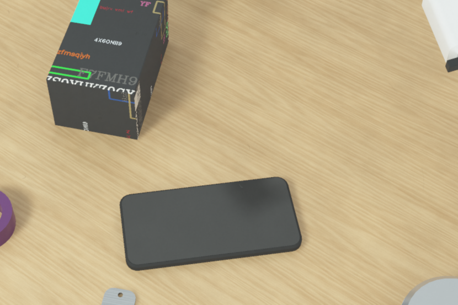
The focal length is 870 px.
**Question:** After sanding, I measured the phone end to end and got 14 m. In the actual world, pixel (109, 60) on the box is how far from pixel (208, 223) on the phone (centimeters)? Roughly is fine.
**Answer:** 16 centimetres.

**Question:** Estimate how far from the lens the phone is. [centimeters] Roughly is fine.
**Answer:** 70 centimetres.

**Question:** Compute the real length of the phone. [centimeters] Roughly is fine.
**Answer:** That 14 m doesn't fit this picture. I'd estimate 14 centimetres.

